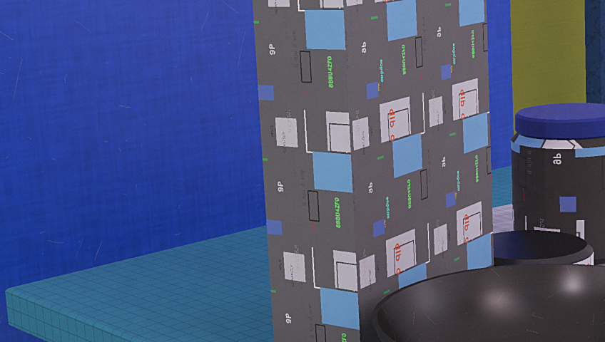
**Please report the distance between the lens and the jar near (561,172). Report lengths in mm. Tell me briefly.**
Approximately 932 mm.

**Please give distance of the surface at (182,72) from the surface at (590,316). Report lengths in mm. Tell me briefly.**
470 mm or so.

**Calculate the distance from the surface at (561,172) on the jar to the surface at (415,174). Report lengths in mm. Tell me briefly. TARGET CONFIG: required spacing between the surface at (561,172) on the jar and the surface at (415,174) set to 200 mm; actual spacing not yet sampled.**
I'd say 202 mm.

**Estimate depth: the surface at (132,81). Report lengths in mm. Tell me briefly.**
Looks like 1078 mm.

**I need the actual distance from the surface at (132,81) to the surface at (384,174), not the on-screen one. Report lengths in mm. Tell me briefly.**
I get 391 mm.

